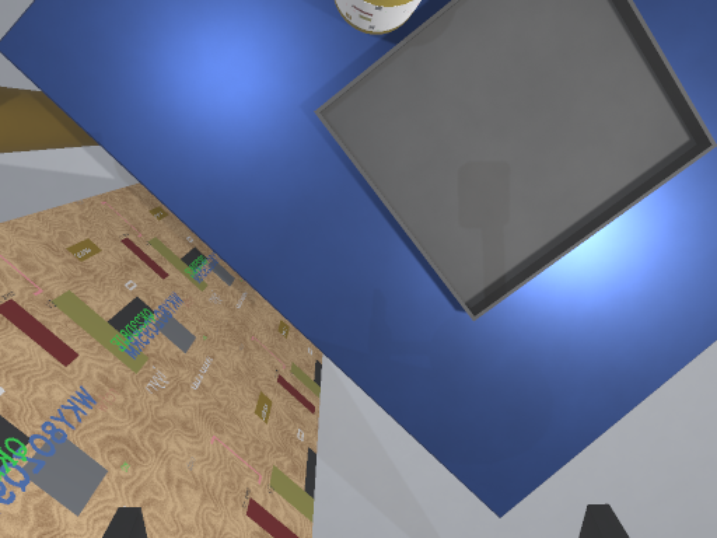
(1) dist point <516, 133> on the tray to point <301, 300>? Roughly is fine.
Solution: Around 22 cm
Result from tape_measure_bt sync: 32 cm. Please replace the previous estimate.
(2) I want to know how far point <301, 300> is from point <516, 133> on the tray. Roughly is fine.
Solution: 32 cm
